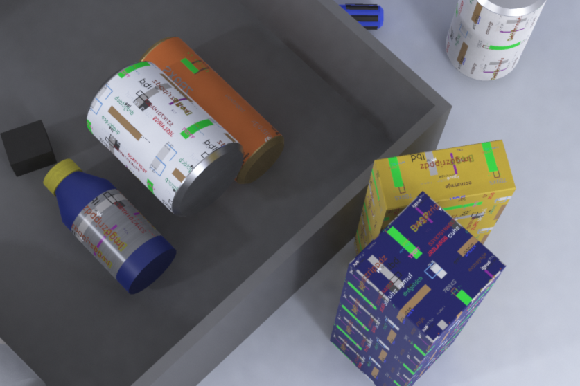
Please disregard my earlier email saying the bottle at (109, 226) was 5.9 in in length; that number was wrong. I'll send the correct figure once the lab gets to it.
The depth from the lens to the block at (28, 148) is 35.8 in.
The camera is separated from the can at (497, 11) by 34.2 in.
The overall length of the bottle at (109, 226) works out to 4.8 in.
